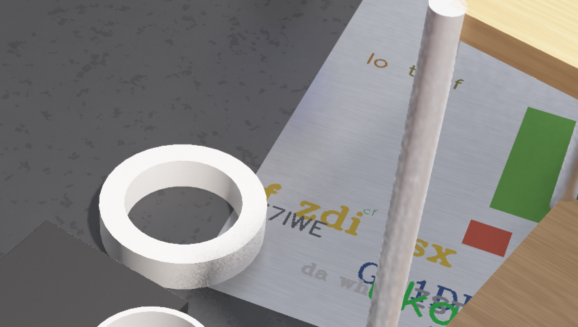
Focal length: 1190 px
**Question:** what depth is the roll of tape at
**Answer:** That's 73.2 cm.

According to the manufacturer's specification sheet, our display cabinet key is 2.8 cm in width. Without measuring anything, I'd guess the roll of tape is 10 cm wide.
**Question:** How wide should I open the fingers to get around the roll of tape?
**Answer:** The roll of tape: about 10.5 cm.

